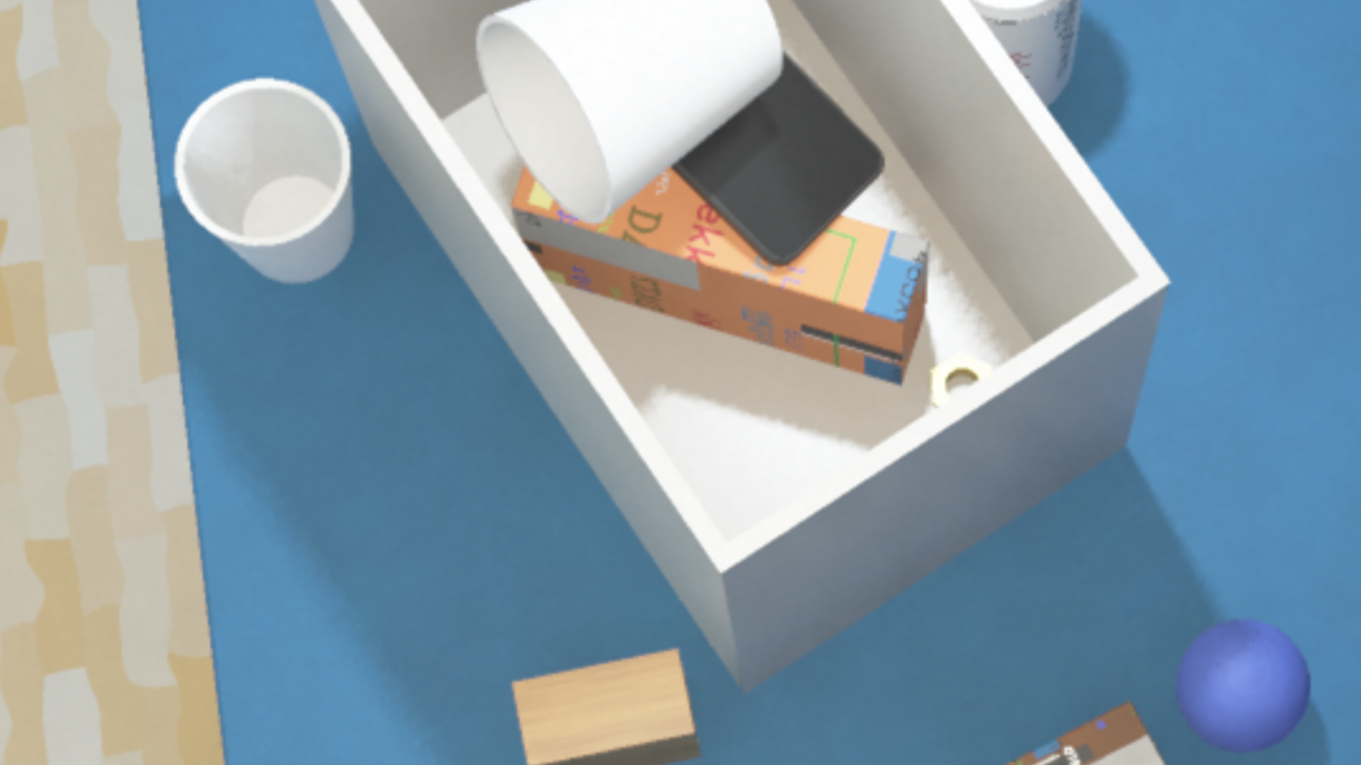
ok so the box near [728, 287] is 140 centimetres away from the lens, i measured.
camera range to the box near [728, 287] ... 140 centimetres.
